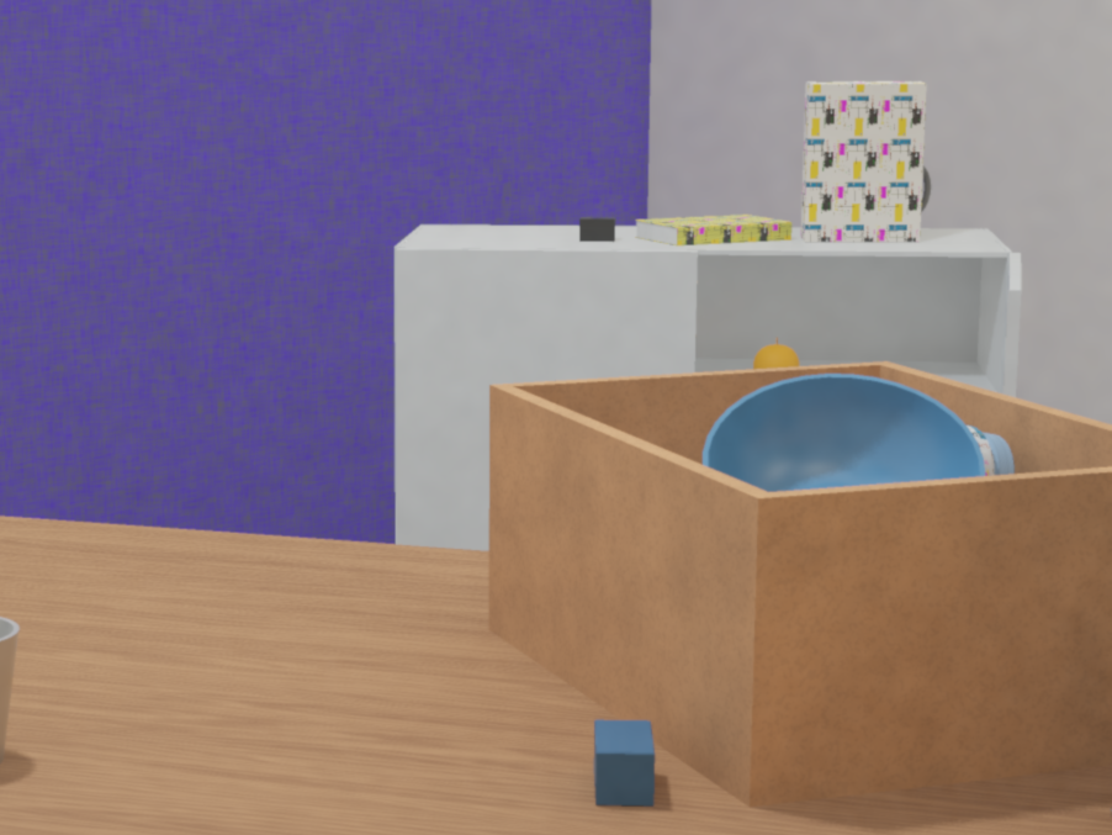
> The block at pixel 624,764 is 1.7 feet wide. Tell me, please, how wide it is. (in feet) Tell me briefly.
That 1.7 feet doesn't fit this picture. I'd estimate 0.1 feet.
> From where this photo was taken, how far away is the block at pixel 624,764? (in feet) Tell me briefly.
The depth is 4.4 feet.
